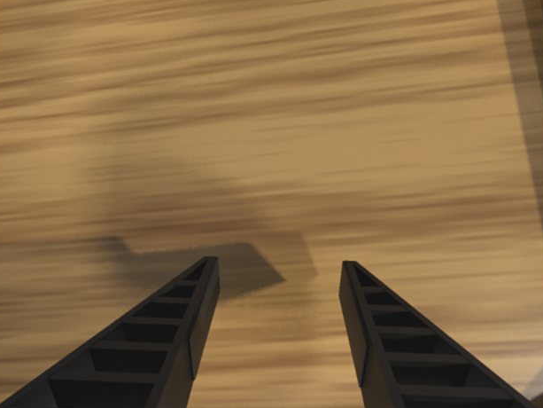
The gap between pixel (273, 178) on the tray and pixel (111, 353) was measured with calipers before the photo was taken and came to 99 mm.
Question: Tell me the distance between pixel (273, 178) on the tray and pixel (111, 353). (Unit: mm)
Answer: 99 mm.

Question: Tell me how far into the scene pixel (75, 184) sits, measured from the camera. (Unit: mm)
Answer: 172 mm.

